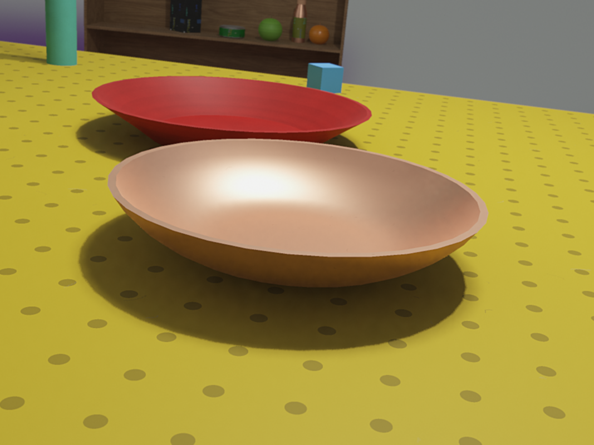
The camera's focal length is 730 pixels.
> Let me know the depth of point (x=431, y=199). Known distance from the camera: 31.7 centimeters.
31.7 centimeters.
